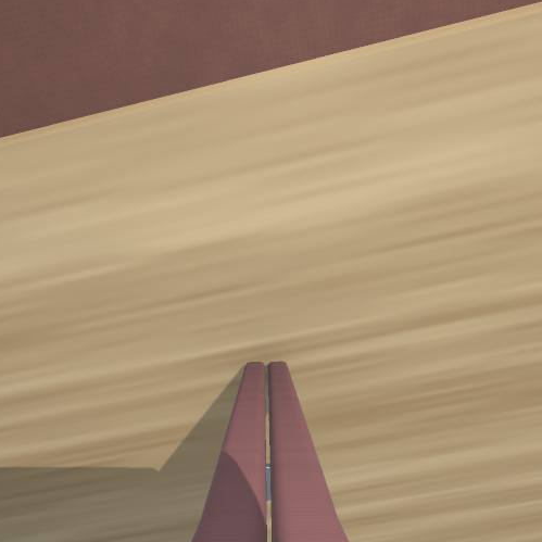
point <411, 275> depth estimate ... 4 inches.
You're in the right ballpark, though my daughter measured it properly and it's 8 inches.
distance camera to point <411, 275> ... 8 inches.
